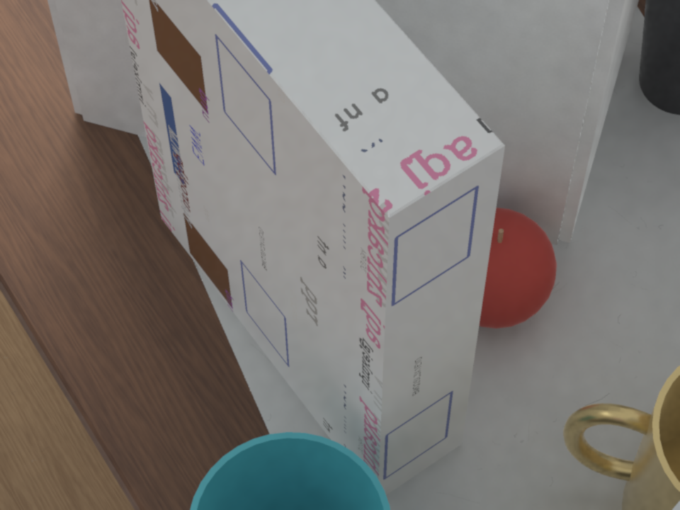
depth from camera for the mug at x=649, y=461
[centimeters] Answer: 80.9 cm.
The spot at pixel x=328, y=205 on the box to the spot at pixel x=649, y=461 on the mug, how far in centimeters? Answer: 21.6 cm.
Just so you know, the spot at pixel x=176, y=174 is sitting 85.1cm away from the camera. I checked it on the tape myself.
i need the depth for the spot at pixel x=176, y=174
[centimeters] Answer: 85.1 cm.
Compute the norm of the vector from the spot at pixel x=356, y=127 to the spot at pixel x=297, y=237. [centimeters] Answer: 10.6 cm.
